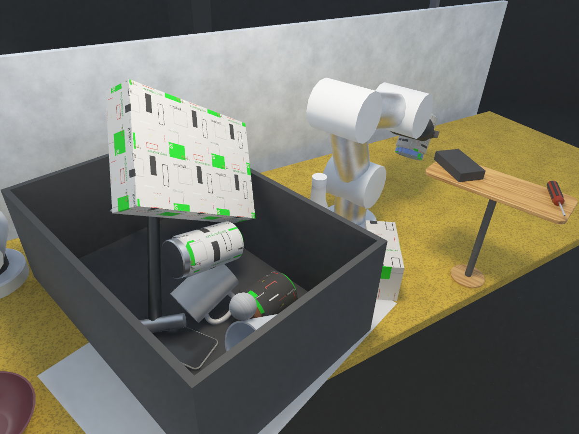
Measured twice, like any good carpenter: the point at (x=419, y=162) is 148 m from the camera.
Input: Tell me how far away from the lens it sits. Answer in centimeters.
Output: It looks closer to 148 cm, so I'd double-check that 148 m.
